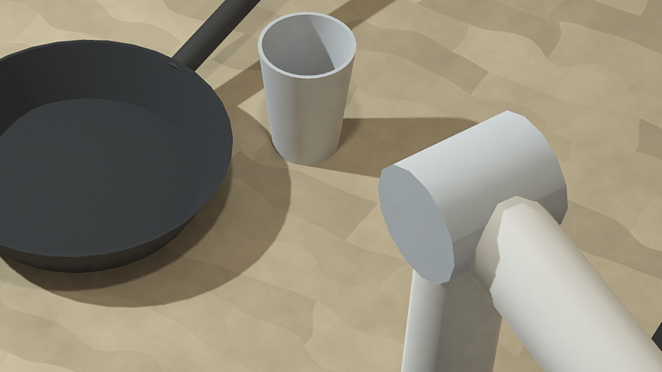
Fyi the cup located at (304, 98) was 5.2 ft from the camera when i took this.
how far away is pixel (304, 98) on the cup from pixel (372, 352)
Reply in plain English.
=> It comes to 0.7 ft.
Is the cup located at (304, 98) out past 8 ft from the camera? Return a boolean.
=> false
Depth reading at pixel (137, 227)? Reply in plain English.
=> 5.2 ft from the camera.
